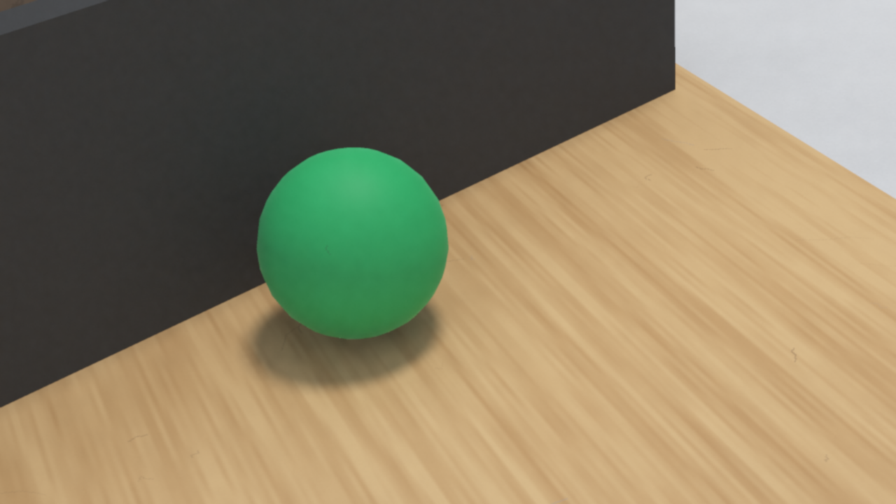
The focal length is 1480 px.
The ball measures 39 mm across.
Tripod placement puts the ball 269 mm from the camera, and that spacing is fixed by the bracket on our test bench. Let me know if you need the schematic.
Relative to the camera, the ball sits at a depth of 269 mm.
